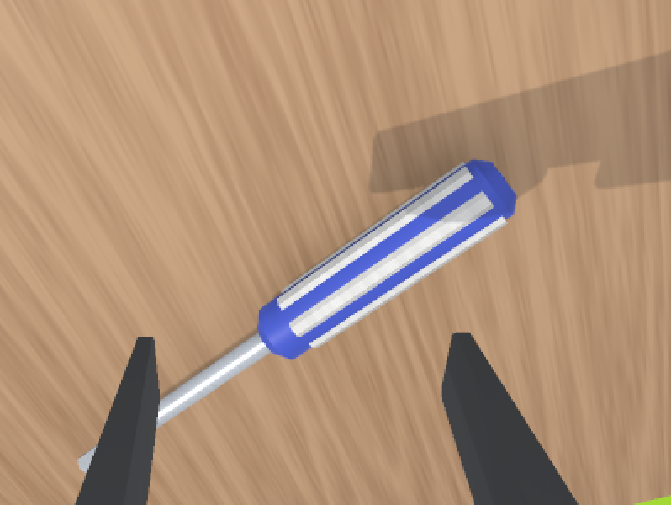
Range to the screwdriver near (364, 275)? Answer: 167 mm.
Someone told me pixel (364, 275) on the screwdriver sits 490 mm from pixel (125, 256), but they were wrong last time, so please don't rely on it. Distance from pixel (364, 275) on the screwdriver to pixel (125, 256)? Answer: 61 mm.
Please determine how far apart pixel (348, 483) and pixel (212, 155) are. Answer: 128 mm.
